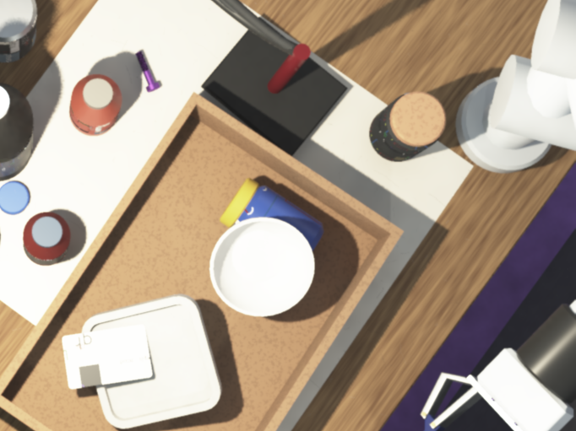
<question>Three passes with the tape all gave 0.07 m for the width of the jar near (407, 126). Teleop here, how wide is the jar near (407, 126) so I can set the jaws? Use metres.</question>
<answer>0.07 m.</answer>
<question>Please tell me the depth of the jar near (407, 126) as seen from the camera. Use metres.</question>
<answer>Approx. 2.28 m.</answer>
